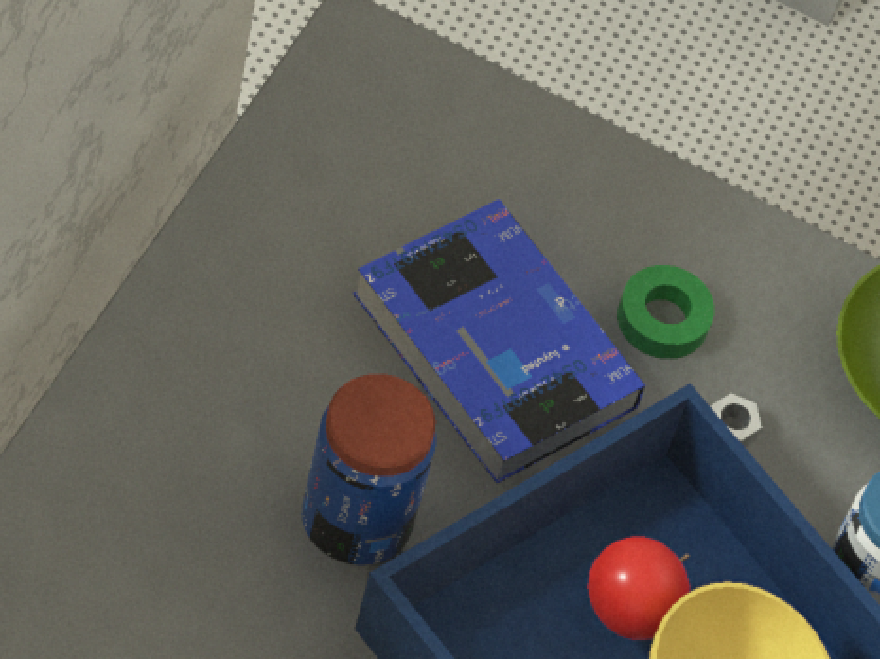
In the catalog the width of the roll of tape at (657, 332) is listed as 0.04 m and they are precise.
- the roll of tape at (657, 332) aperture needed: 0.04 m
